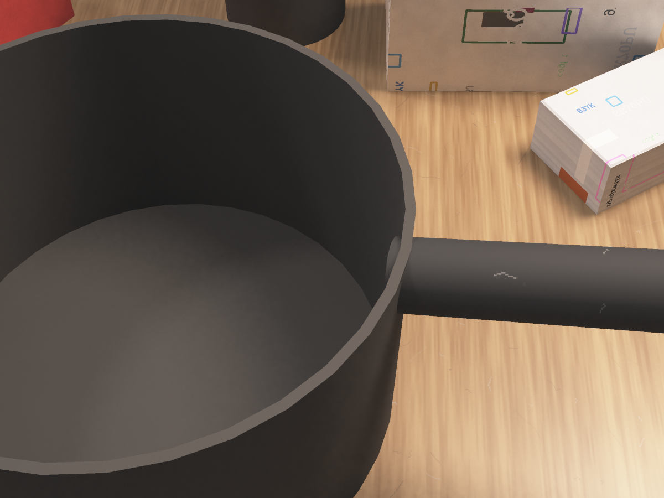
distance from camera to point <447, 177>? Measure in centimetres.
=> 40.2 cm
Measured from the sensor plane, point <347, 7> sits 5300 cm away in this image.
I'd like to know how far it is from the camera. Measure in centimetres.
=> Roughly 47.7 cm. The 5300 cm figure must have the wrong number or unit.
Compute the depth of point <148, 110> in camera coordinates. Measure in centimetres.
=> 35 cm
